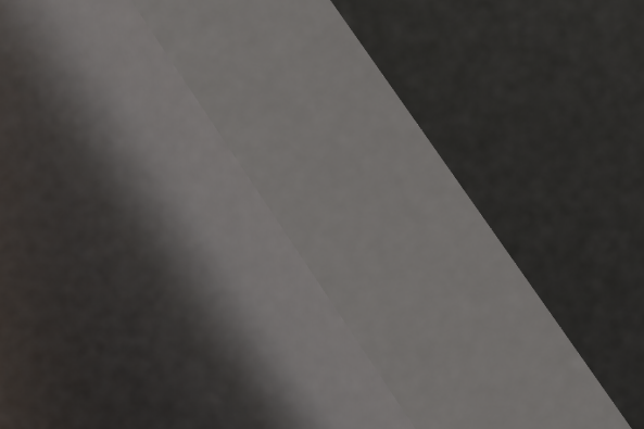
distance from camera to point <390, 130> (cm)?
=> Approximately 44.6cm
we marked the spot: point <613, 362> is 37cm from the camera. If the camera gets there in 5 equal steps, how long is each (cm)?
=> 7.4cm
